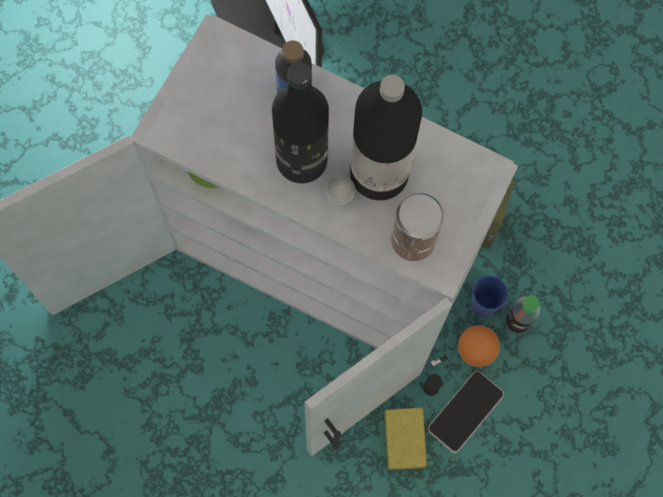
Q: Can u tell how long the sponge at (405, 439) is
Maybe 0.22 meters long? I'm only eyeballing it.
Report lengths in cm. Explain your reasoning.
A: Depth ≈ 218.8 cm
Edge pixels: (403, 408), (407, 469)
Span in pixels = √((407 − 403)² + (469 − 408)²) = 61 px
Focal length ≈ 1190 px
True span = depth × span in pixels / focal length = 218.8 × 61 / 1190 = 11.2 cm
